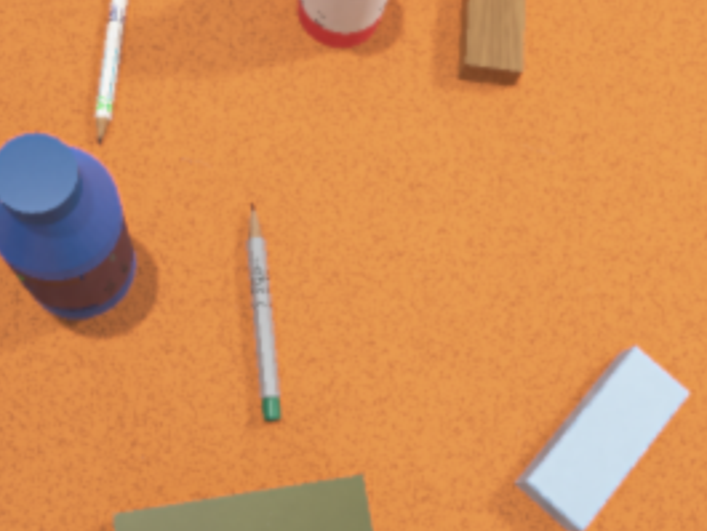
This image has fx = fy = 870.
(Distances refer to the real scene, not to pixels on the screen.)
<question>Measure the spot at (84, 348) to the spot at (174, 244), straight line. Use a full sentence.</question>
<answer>The vector from the spot at (84, 348) to the spot at (174, 244) has a length of 6.6 centimetres.</answer>
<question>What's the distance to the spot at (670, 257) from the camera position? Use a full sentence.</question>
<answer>The distance from the camera to the spot at (670, 257) is 45.5 centimetres.</answer>
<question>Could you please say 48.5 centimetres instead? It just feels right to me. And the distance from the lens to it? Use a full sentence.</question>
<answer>The camera is separated from the spot at (670, 257) by 45.5 centimetres.</answer>
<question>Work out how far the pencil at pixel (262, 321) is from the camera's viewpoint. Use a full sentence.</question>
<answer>The z-distance from the camera to the pencil at pixel (262, 321) is 40.2 centimetres.</answer>
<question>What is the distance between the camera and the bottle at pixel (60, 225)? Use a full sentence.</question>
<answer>The bottle at pixel (60, 225) is at a depth of 31.1 centimetres.</answer>
